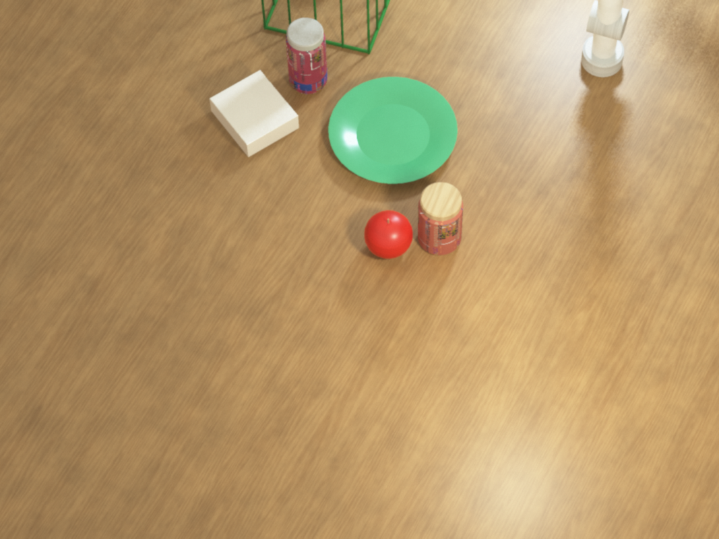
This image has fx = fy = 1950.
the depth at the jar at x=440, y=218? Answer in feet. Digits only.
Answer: 9.7
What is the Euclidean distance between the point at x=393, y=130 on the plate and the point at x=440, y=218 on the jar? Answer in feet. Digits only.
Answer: 0.9
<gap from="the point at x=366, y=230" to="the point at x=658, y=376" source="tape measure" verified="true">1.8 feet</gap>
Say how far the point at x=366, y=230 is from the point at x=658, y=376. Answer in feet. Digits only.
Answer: 1.8
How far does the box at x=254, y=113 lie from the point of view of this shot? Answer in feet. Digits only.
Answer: 11.4
